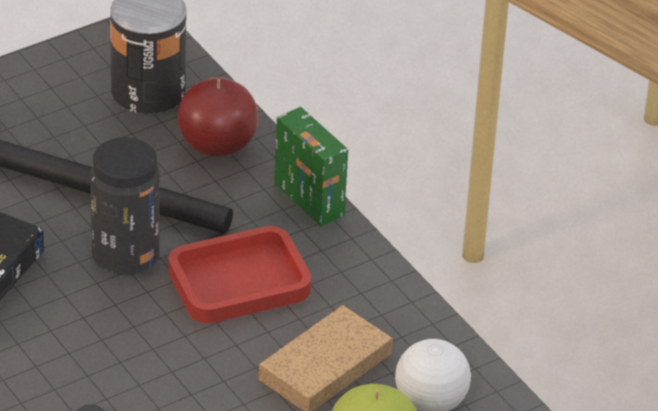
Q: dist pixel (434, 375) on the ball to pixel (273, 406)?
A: 0.15 metres.
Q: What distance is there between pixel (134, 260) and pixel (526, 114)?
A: 1.39 metres.
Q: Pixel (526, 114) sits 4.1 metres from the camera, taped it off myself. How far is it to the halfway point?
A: 2.05 metres.
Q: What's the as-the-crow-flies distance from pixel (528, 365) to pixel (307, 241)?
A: 0.92 metres.
